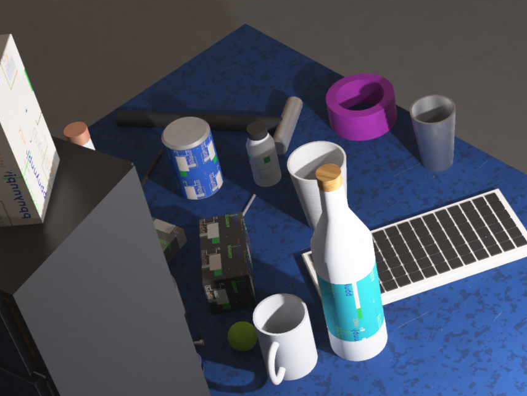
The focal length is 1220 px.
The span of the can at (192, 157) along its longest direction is 12.6 cm.
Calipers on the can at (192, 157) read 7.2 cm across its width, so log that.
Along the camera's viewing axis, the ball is 160.9 cm out.
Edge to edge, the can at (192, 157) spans 7.2 cm.
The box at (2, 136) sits 109.4 cm from the camera.
